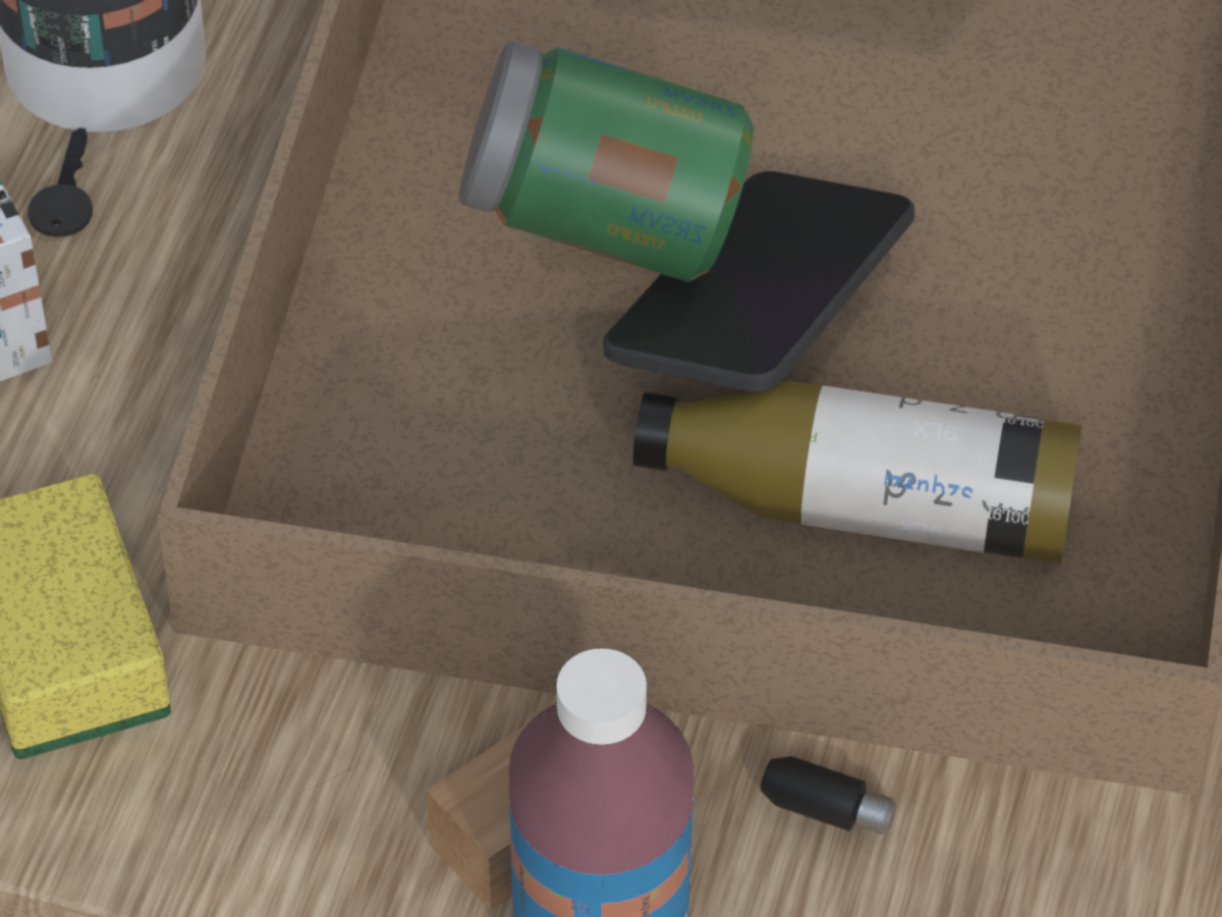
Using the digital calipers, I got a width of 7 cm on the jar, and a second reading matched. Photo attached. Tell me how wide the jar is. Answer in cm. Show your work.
Actual span ≈ 7.0 cm (given)
No estimate is needed, so the answer is 7.0 cm.
